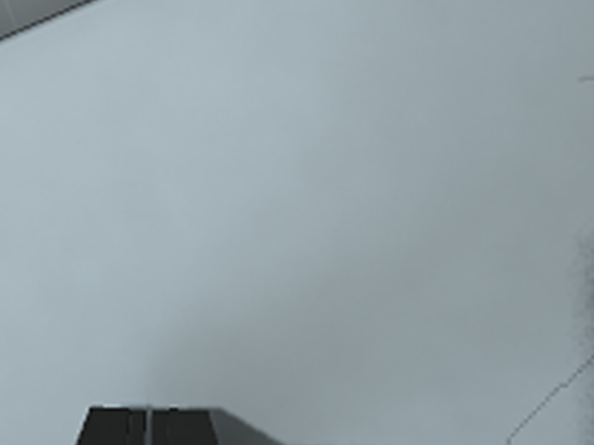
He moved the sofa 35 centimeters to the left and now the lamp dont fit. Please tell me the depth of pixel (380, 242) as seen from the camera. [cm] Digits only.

12.1

